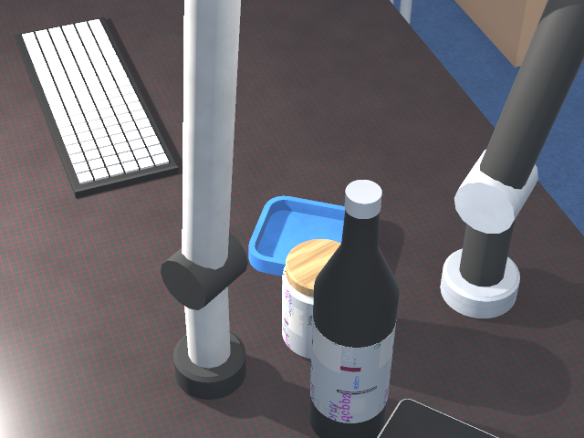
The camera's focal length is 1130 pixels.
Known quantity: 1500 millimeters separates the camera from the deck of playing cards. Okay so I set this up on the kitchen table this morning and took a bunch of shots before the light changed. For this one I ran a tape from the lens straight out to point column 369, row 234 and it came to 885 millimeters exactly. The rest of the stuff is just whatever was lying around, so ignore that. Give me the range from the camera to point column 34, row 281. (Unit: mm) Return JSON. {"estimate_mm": 1188}
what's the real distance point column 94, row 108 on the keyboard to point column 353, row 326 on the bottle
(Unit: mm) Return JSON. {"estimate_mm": 586}
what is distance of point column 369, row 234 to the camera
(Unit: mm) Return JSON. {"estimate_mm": 885}
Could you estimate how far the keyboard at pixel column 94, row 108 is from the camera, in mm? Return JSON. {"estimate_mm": 1381}
